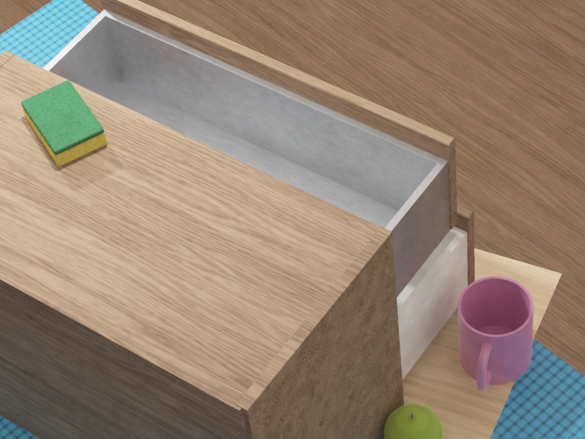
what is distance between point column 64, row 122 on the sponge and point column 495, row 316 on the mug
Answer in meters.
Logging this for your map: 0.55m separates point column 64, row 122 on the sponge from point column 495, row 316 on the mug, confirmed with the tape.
0.55m
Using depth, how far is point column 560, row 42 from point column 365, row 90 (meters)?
Straight line: 0.37m.
